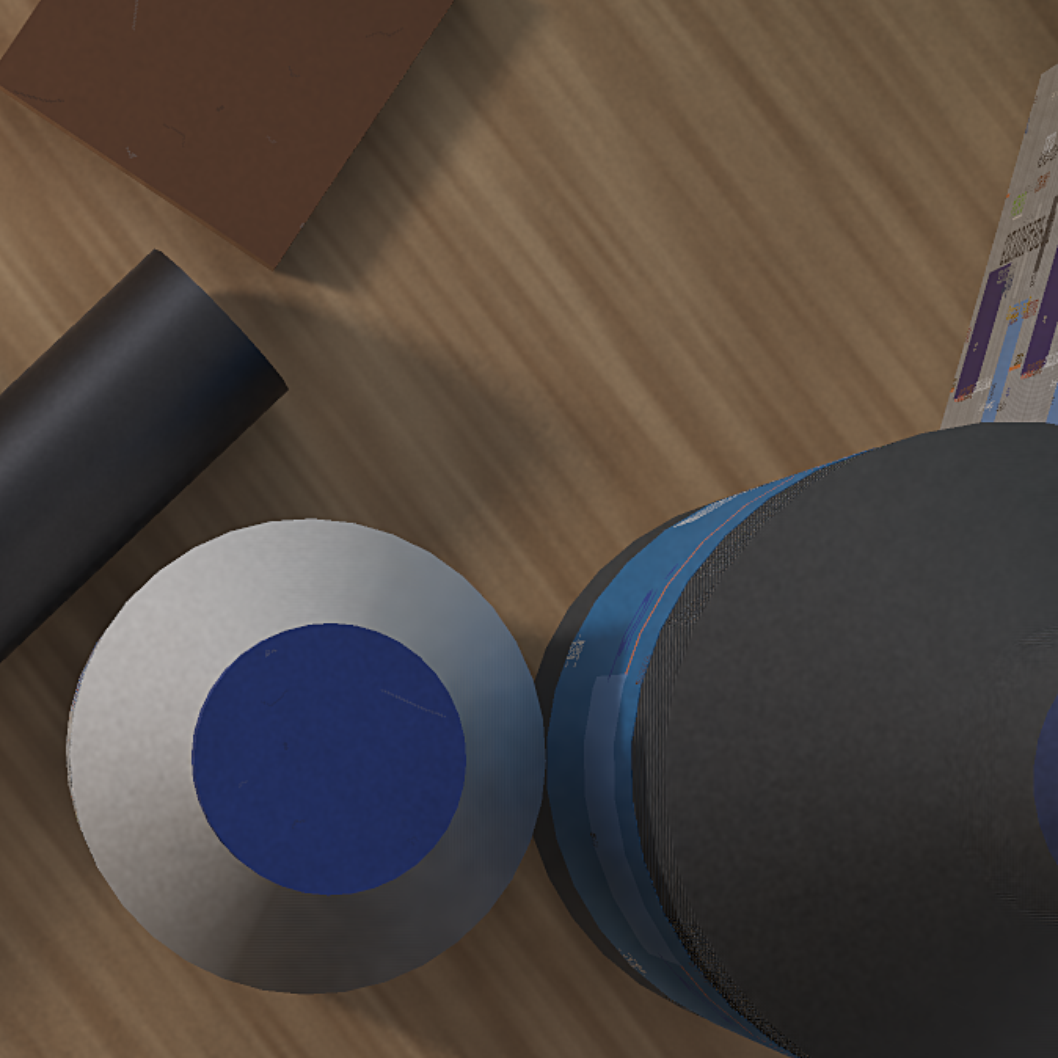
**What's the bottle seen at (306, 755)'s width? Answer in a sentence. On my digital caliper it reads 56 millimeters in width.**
Edge to edge, the bottle seen at (306, 755) spans 56 millimeters.

